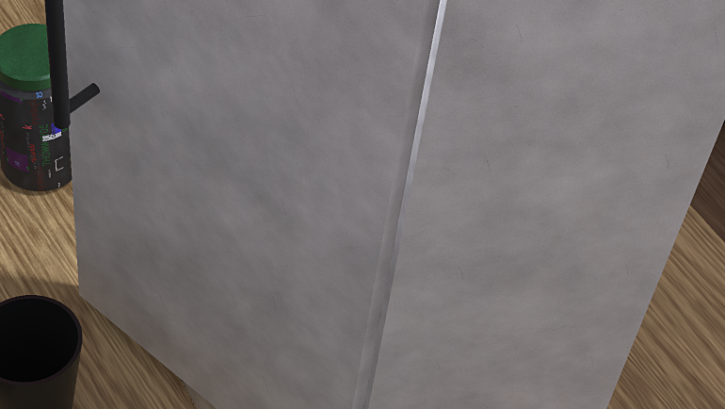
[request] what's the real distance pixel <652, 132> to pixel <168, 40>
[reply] 29.1 centimetres.
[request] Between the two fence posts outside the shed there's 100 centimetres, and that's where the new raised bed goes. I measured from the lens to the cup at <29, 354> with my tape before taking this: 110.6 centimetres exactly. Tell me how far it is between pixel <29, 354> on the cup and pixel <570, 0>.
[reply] 53.4 centimetres.
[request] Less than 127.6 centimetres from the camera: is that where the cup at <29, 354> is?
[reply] Yes.
